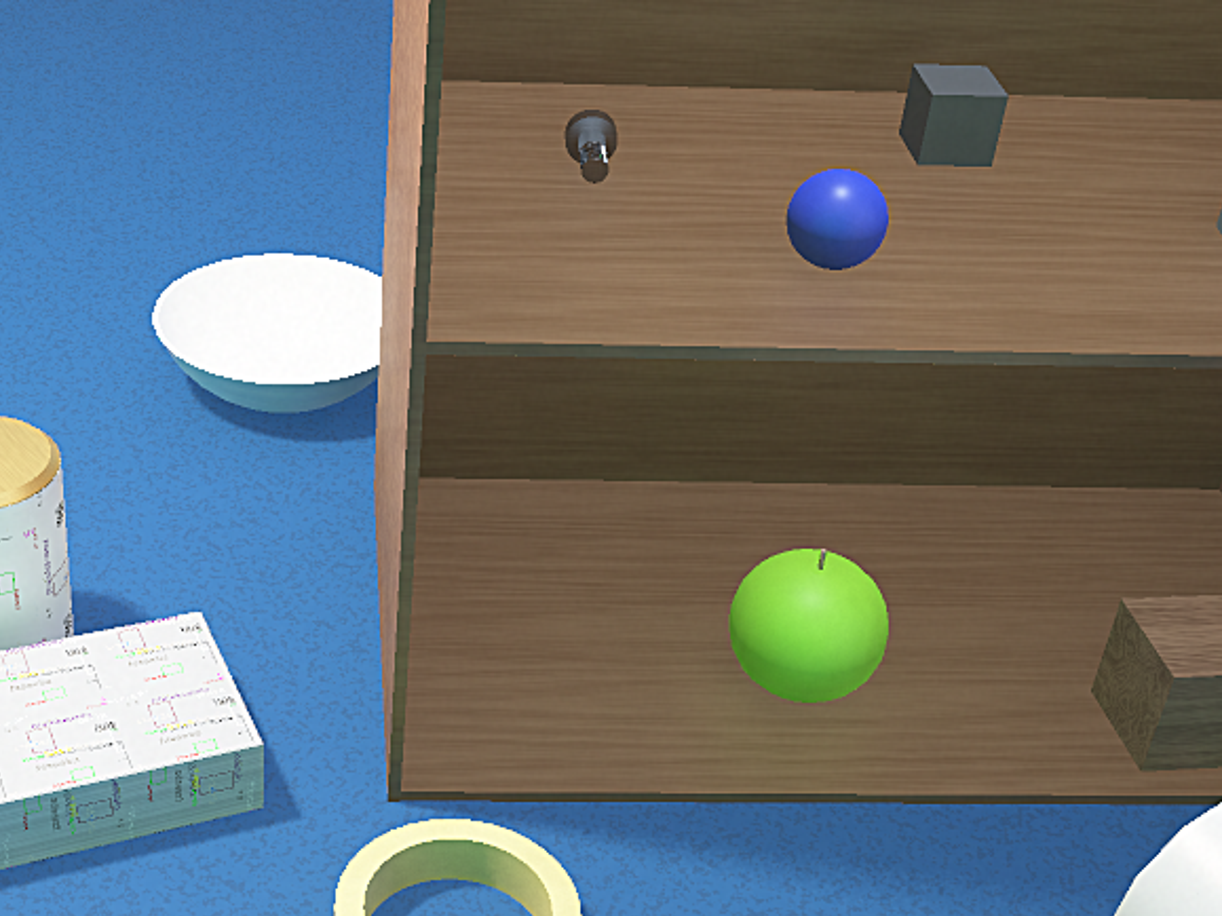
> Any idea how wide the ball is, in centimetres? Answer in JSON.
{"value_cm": 3.8}
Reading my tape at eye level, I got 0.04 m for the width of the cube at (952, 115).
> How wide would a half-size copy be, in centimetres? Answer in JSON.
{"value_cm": 2}
